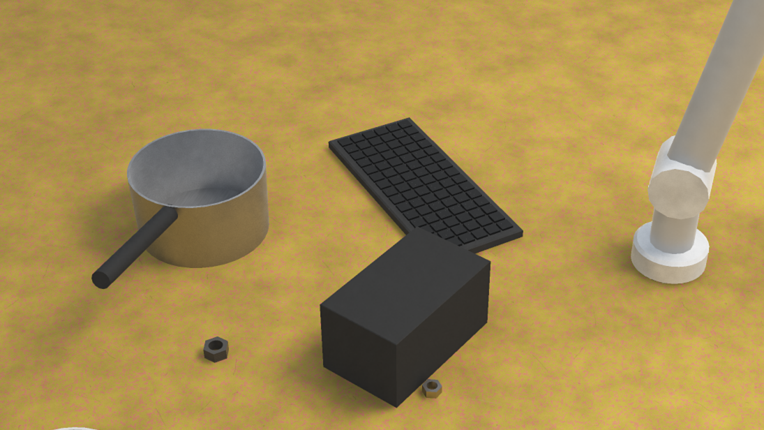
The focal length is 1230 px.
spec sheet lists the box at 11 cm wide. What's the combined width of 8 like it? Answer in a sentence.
It works out to 88 cm.
